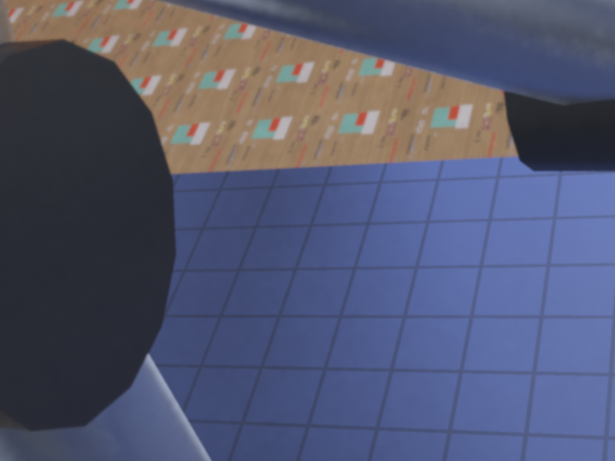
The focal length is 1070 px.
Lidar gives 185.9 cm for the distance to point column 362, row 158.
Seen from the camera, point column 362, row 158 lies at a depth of 185.9 cm.
